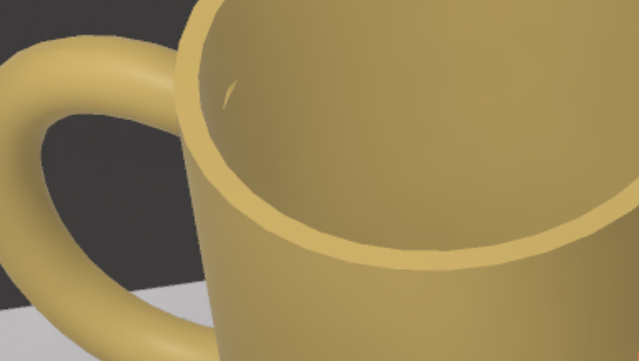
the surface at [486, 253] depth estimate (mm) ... 571
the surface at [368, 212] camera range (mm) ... 651
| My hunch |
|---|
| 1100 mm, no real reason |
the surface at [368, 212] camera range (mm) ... 651
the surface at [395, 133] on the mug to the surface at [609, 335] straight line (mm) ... 67
